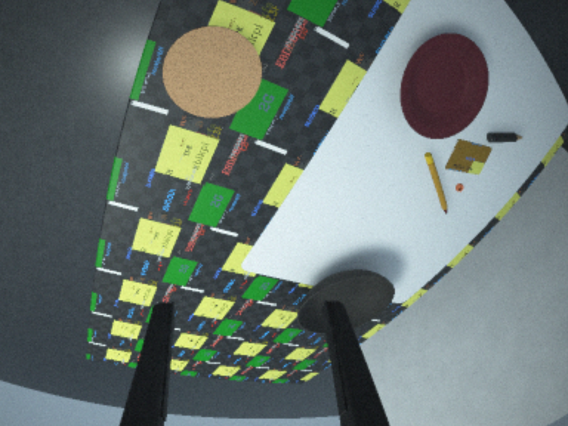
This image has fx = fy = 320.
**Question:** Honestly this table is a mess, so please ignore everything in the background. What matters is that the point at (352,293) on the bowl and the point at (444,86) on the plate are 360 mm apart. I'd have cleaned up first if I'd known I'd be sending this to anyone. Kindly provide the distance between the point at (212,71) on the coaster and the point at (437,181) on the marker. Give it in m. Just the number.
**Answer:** 0.301

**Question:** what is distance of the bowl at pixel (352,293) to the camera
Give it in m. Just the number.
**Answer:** 0.538

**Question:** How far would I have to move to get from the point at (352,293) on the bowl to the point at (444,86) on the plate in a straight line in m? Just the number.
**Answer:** 0.36

